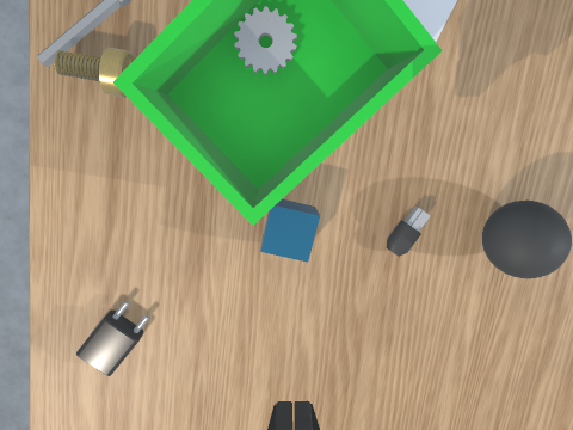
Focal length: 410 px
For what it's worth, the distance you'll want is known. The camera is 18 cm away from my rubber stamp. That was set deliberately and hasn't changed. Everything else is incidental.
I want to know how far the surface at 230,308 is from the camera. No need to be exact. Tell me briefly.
Close to 33 cm.
